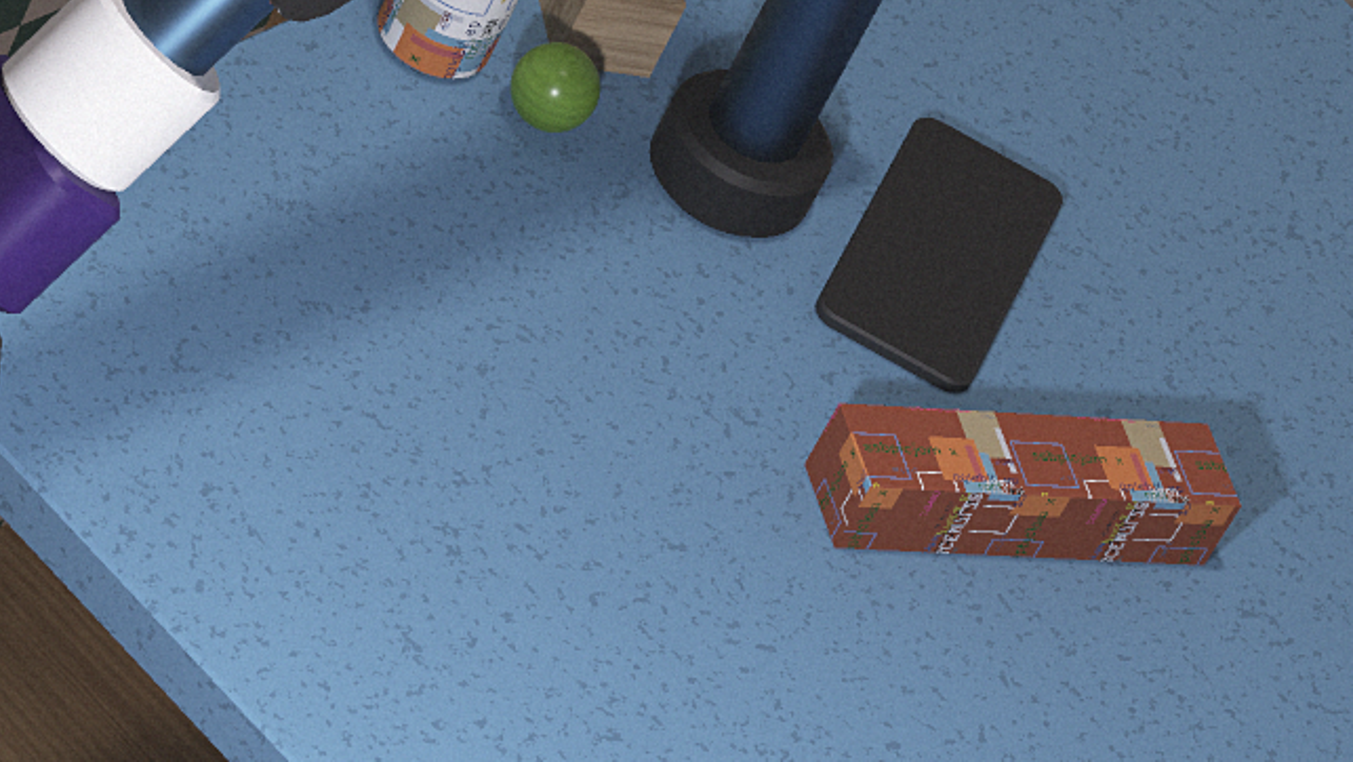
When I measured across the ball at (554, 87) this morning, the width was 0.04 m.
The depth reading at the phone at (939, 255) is 3.19 m.
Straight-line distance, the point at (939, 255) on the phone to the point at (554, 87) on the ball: 0.2 m.
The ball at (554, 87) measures 0.04 m across.
